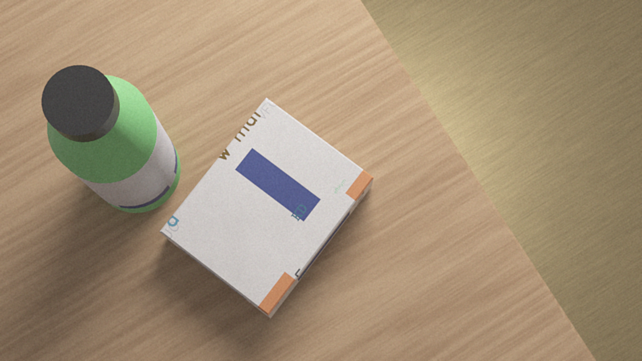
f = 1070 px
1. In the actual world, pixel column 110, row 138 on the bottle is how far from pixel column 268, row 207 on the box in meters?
0.118m.
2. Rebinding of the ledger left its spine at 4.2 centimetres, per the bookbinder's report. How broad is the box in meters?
0.073m.
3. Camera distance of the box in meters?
0.554m.
